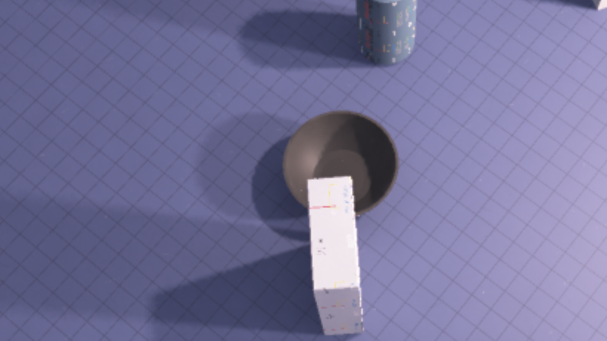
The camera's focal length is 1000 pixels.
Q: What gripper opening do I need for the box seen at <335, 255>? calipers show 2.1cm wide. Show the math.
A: Real span ~ 2.1 cm (from the question)
So the width is 2.1 cm.
